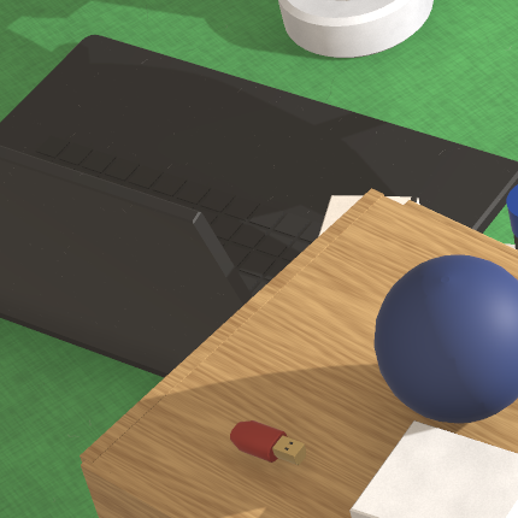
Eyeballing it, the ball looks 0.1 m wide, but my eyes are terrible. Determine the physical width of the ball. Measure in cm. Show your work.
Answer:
Depth ≈ 123.5 cm
Edge pixels: (398, 398), (517, 279)
Apparent size = √((517 − 398)² + (398 − 279)²) = 168 px
Focal length ≈ 2890 px
Physical size = depth × apparent size / focal length = 123.5 × 168 / 2890 = 7.2 cm
